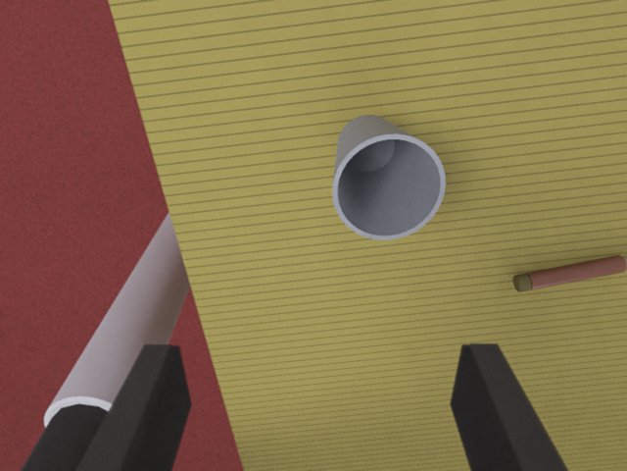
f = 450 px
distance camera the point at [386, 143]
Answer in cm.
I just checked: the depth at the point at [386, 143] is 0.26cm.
That 0.26cm doesn't fit this picture. I'd estimate 34.8cm.

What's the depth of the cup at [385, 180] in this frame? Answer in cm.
I'd say 34cm.

